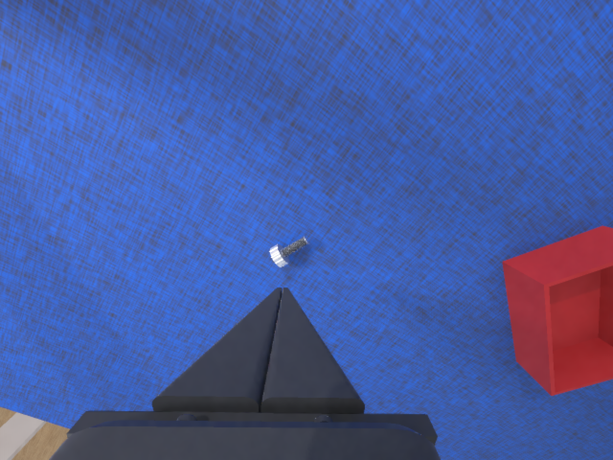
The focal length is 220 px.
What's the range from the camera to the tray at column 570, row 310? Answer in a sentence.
The tray at column 570, row 310 sits 22.6 centimeters from the camera.

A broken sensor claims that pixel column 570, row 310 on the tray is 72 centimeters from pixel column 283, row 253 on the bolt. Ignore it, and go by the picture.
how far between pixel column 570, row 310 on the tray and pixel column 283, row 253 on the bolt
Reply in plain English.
Straight-line distance, pixel column 570, row 310 on the tray to pixel column 283, row 253 on the bolt: 30.2 centimeters.

